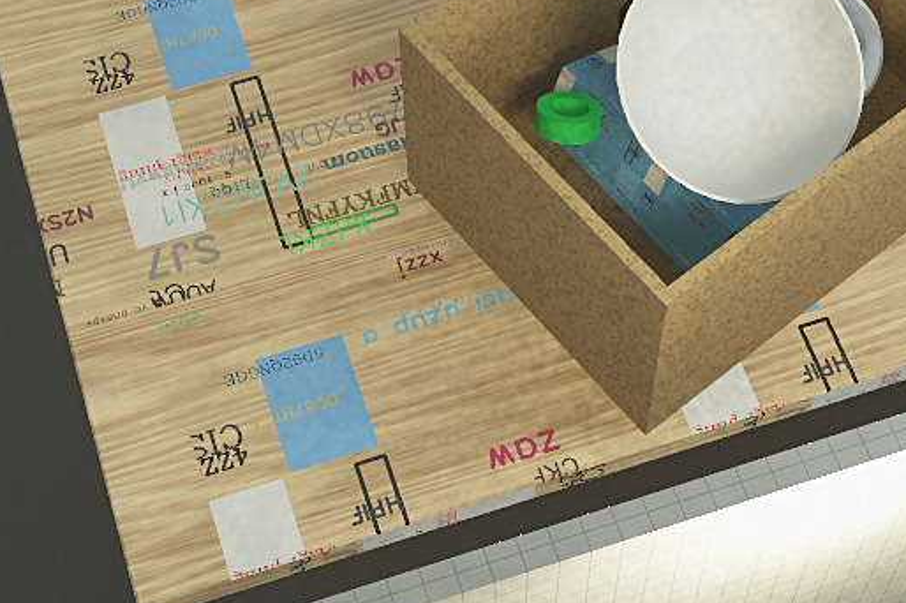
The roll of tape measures 0.05 m across.
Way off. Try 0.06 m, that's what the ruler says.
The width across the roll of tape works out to 0.06 m.
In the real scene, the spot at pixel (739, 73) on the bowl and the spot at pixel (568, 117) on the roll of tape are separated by 0.16 m, point to point.
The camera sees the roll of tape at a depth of 1.88 m.
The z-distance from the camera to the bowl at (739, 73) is 1.83 m.
